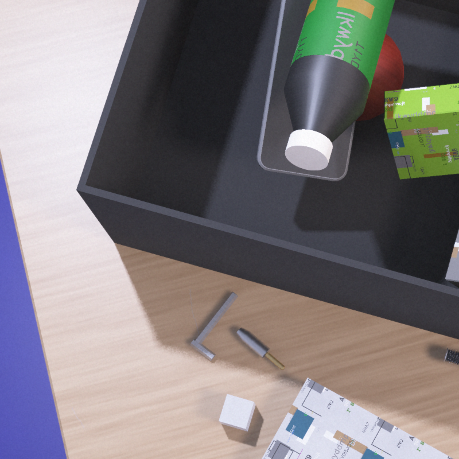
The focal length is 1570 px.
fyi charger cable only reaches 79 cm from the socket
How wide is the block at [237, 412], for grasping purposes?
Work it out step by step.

Distance from the camera ≈ 118.1 cm
Endpoints: (222, 408), (251, 417)
Apparent span = √((251 - 222)² + (417 - 408)²) = 30 px
Actual span = distance from the camera × apparent span / focal length = 118.1 × 30 / 1570 = 2.3 cm
